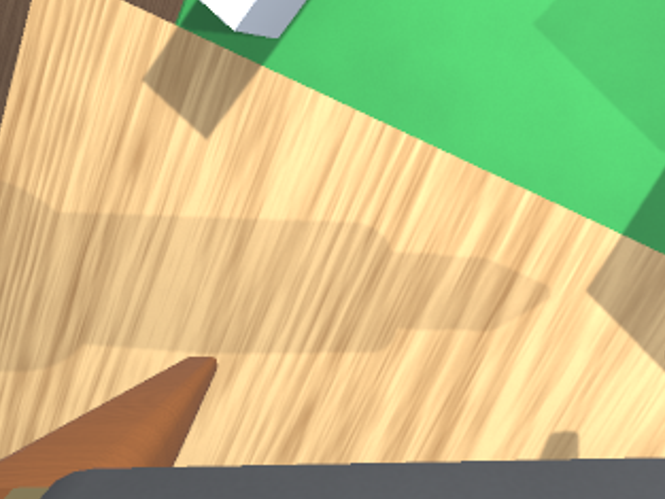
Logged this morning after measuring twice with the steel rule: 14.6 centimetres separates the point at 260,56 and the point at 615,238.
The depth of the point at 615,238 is 20.4 centimetres.
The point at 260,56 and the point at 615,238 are 14.6 centimetres apart.
